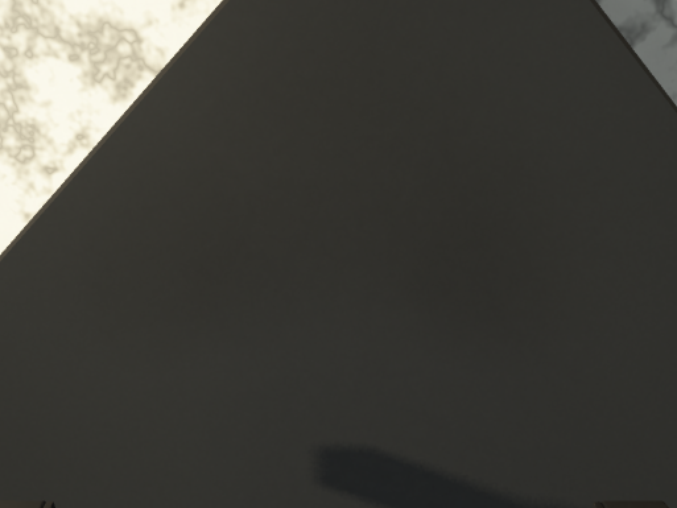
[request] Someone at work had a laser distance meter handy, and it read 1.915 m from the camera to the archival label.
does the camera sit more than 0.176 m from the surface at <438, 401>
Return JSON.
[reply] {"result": false}
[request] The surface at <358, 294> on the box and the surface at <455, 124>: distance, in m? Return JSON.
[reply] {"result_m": 0.033}
